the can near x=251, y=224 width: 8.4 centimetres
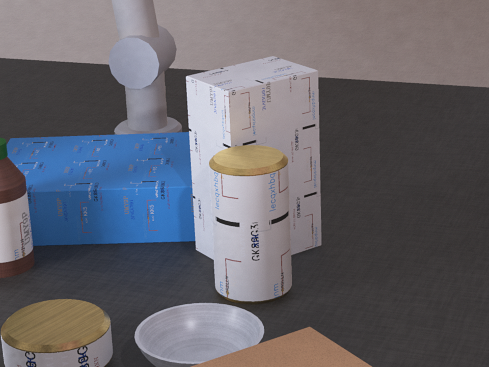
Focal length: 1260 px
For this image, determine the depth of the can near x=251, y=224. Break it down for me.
Actual size ≈ 8.4 cm (your figure)
Endpoints: (212, 225), (290, 223)
Apparent size = √((290 - 212)² + (225 - 223)²) = 78 px
Depth = focal length × actual size / apparent size = 1260 × 8.4 / 78 = 135.7 cm
